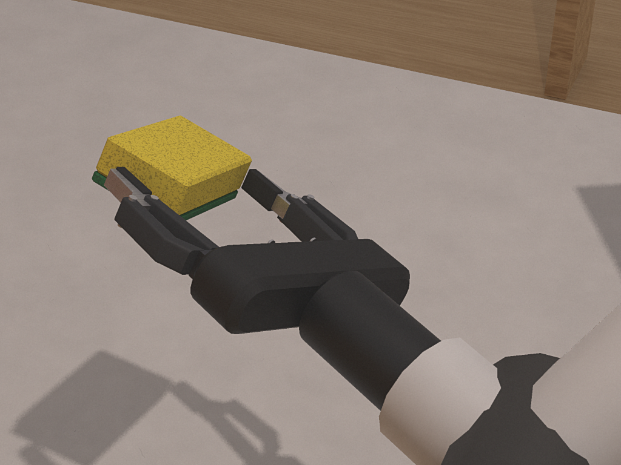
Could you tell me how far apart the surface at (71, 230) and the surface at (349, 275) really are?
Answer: around 50.7 centimeters
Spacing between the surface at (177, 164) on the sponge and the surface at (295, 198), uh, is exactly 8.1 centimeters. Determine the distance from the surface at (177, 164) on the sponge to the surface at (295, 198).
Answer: 8.1 centimeters
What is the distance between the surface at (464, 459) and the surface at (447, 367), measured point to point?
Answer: around 5.6 centimeters
